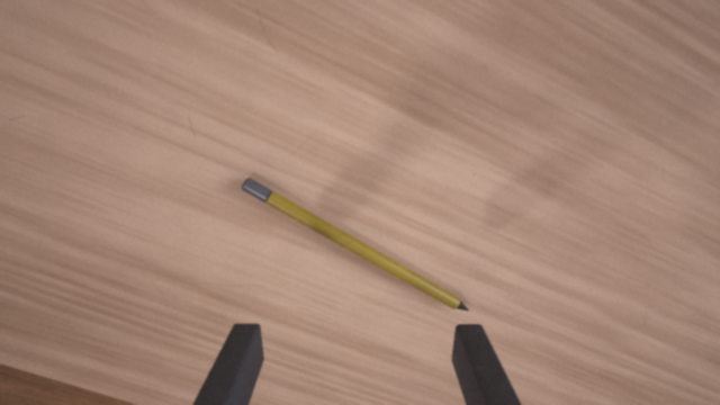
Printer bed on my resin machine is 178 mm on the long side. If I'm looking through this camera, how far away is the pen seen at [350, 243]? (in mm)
169 mm

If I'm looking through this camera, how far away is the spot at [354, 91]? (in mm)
154 mm

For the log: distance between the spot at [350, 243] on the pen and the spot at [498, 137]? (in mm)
88 mm

